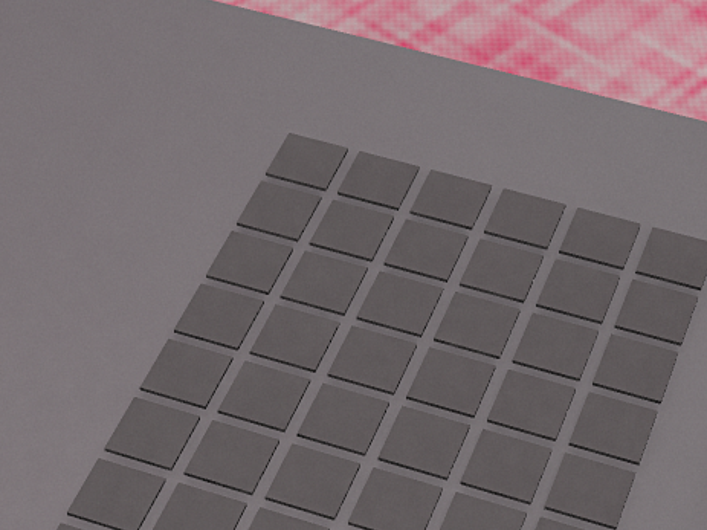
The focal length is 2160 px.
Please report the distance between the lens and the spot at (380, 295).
~507 millimetres
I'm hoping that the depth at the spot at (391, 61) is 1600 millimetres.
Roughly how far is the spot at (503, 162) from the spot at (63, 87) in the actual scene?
~116 millimetres
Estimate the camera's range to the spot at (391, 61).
~569 millimetres
